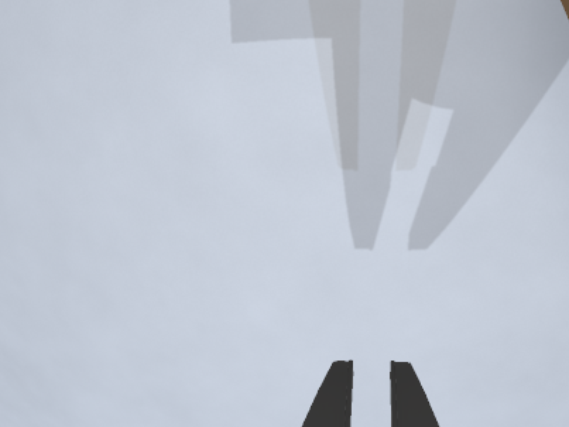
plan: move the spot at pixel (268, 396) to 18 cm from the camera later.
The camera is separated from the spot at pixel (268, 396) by 20.7 cm.
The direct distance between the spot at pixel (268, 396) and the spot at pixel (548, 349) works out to 13.7 cm.
